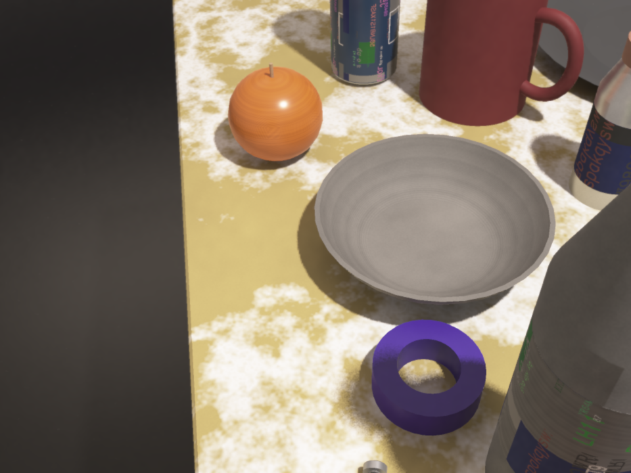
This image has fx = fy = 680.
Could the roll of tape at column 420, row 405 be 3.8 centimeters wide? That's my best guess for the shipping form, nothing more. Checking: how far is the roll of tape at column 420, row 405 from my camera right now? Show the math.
Real span ≈ 5.6 cm
Endpoints: (372, 377), (485, 377)
Span in pixels = 485 - 372 = 113 px
Distance from the camera = focal length * real span / span in pixels = 680 * 5.6 / 113 = 33.7 cm
